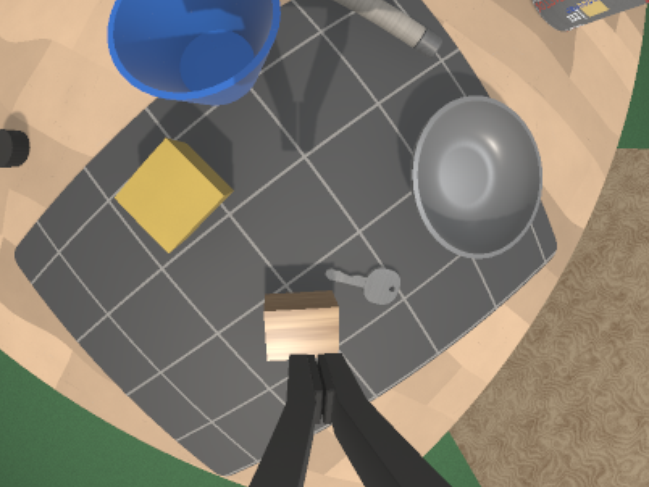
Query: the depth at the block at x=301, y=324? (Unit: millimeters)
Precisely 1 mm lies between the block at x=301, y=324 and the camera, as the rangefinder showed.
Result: I think there's been a mix-up: it looks like 200 mm, not 1 mm.
